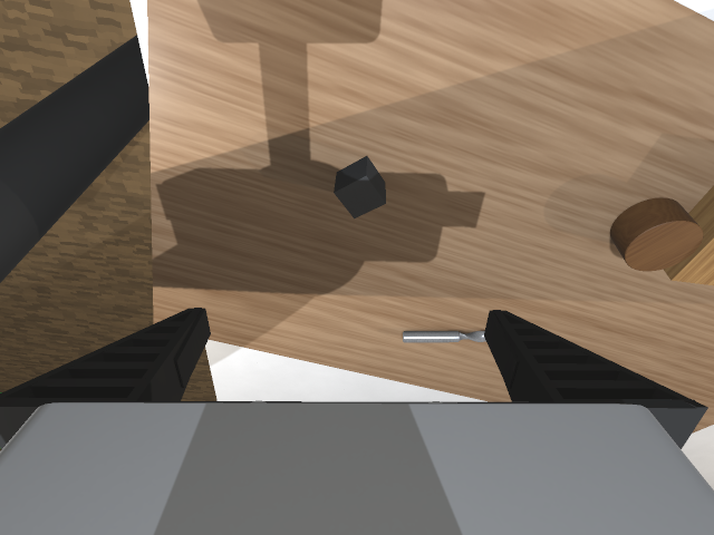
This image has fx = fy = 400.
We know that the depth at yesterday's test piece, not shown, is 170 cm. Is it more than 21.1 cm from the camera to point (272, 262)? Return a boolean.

True

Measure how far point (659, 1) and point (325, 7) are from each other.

Approx. 16.5 cm.

